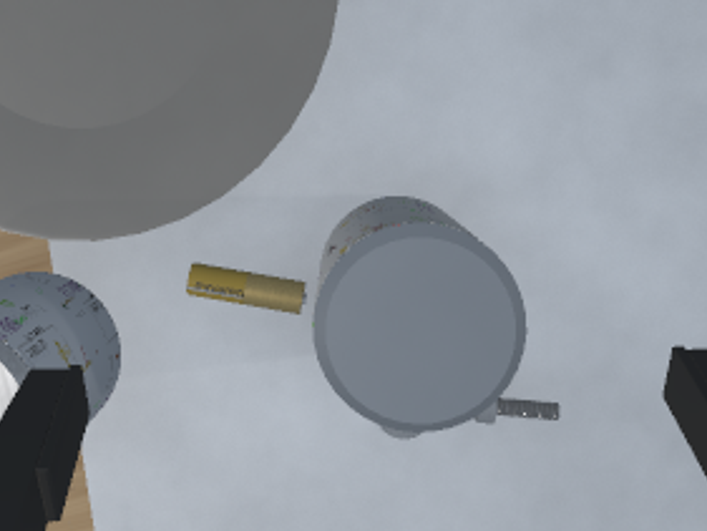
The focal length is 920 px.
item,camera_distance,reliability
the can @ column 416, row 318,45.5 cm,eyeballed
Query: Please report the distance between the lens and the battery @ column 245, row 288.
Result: 39 cm
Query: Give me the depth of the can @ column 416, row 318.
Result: 28.3 cm
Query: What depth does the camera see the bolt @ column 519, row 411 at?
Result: 40.3 cm
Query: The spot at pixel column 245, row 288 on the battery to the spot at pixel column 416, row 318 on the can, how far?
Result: 12.6 cm
